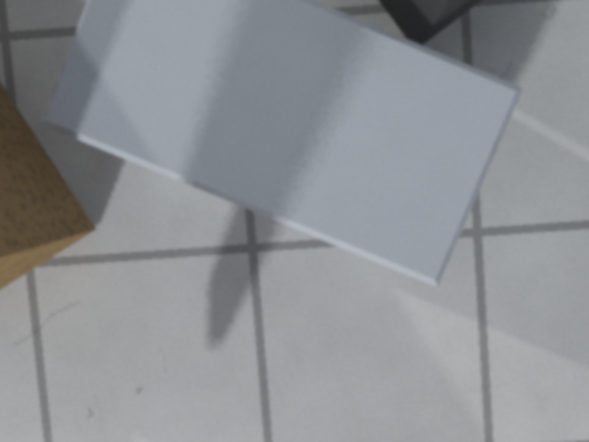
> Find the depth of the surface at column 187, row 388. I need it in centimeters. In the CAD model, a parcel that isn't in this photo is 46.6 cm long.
14.4 cm
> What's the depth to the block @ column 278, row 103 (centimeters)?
10.4 cm
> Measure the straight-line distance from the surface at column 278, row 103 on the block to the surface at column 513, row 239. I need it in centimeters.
7 cm
